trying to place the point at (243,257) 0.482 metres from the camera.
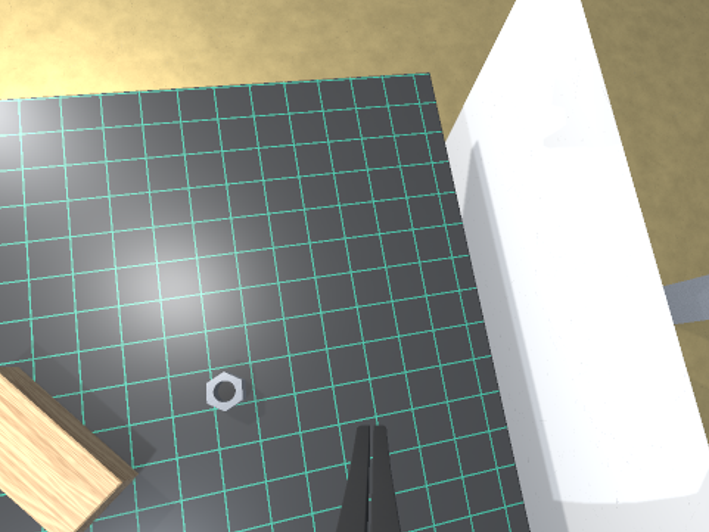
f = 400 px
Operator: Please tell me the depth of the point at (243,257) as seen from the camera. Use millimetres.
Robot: The scene depth at the point at (243,257) is 435 mm.
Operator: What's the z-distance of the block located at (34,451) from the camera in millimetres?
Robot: Along the camera's viewing axis, the block located at (34,451) is 349 mm out.
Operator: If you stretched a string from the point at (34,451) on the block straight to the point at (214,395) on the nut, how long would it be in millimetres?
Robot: Measured point to point, the point at (34,451) on the block and the point at (214,395) on the nut are 144 mm apart.
